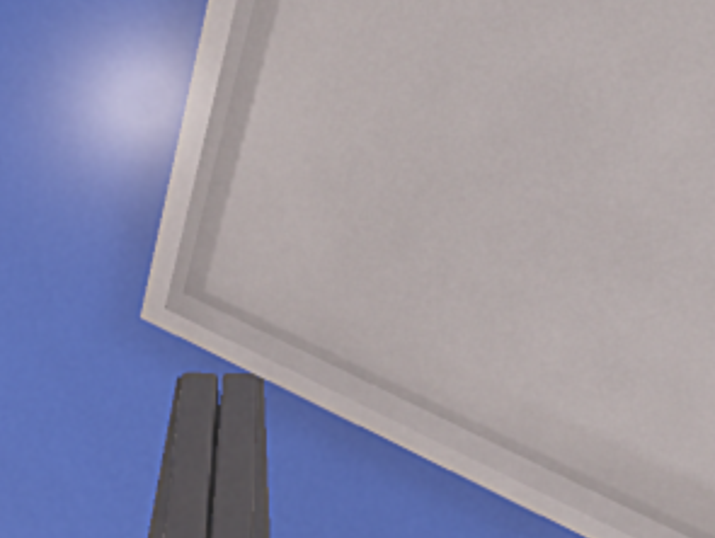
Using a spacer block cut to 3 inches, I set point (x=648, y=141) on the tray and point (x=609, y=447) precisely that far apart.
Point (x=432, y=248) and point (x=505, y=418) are 2 inches apart.
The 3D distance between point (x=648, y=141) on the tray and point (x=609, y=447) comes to 3 inches.
